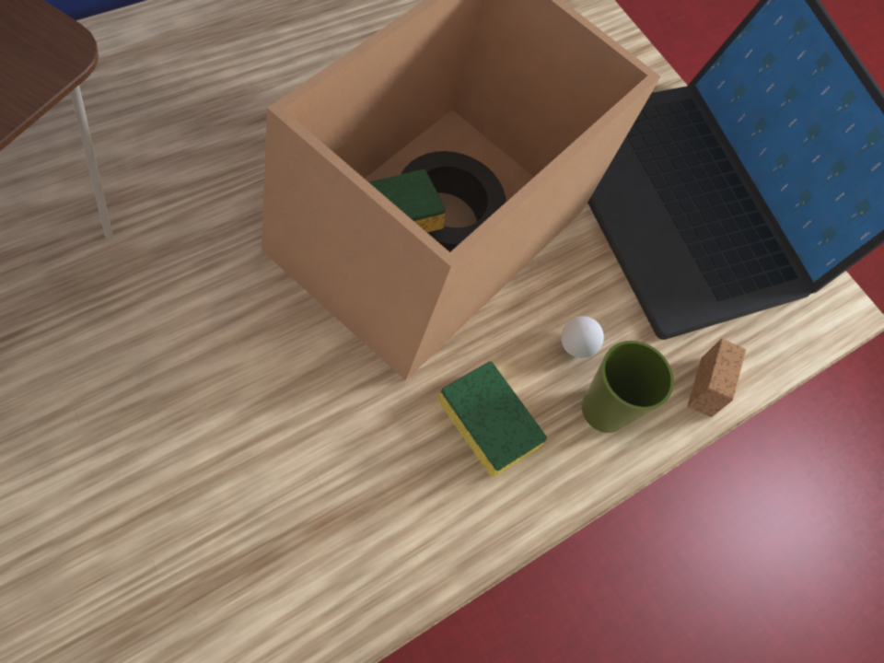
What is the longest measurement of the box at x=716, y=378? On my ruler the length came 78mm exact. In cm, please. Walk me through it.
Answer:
Actual span: about 7.8 cm (given)
No estimate is needed, so the answer is 7.8 cm.
